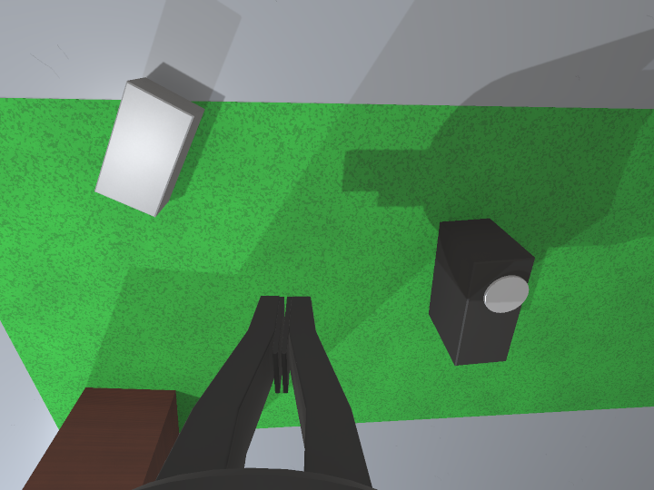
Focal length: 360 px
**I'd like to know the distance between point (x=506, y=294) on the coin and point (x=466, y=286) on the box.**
From point (x=506, y=294) on the coin to point (x=466, y=286) on the box it is 2.2 cm.

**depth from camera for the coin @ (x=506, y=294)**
Measured from the camera, the coin @ (x=506, y=294) is 20.3 cm away.

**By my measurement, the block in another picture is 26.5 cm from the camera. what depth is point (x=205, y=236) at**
In camera coordinates, point (x=205, y=236) has a depth of 23.3 cm.

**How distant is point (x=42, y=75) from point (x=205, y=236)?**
Taking depth into account, point (x=205, y=236) and point (x=42, y=75) are 11.7 cm apart.

